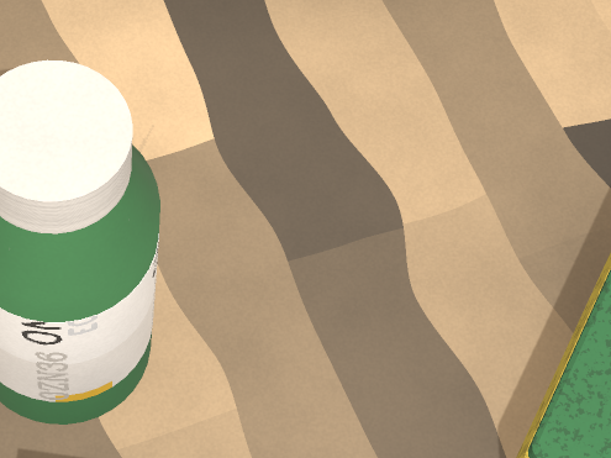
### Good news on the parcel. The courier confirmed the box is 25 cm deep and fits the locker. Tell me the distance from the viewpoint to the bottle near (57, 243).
~31.9 cm

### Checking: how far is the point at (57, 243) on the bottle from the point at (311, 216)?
~11.4 cm

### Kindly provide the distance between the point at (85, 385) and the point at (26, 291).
~5 cm

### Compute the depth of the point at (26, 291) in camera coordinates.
~32.7 cm

